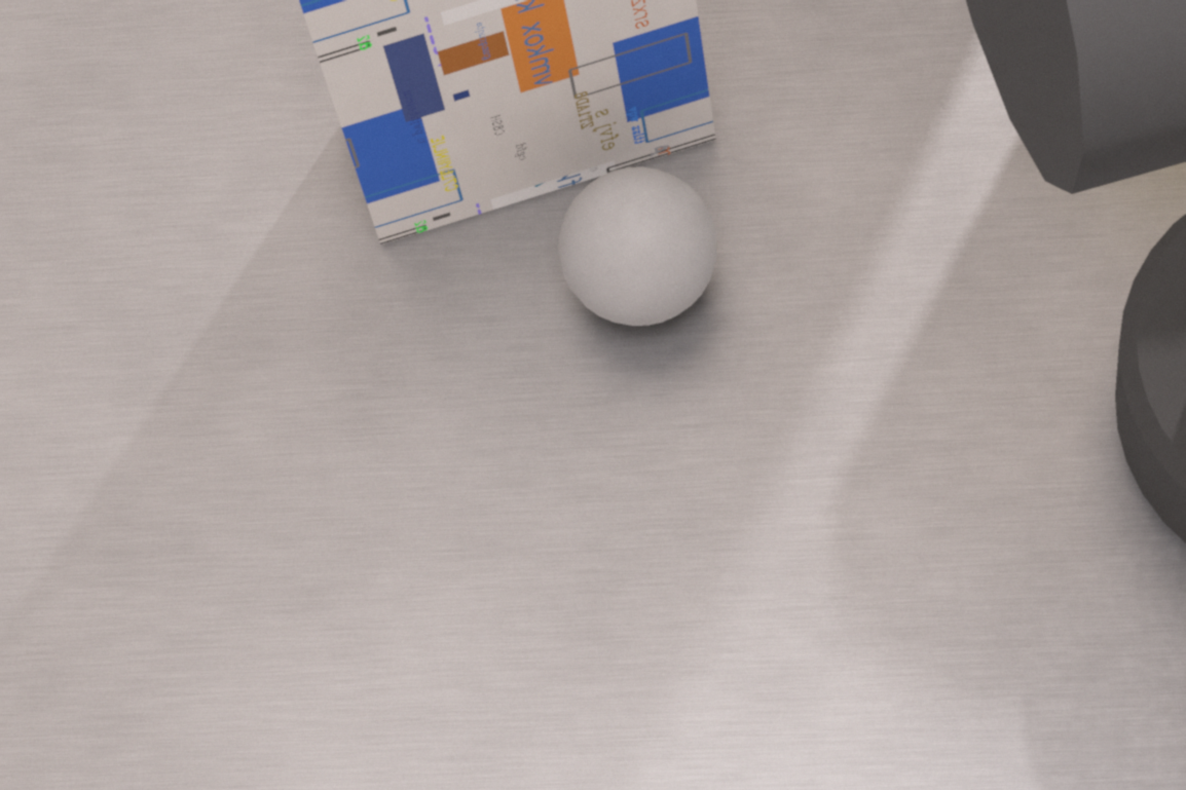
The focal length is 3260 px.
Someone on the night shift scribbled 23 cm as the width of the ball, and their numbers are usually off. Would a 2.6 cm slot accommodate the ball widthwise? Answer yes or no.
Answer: No
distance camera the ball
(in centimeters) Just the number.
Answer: 79.8
